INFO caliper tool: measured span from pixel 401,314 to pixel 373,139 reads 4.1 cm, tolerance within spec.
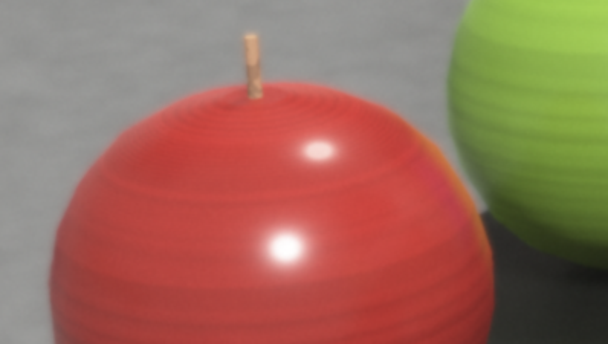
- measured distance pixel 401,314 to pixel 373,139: 4.1 cm
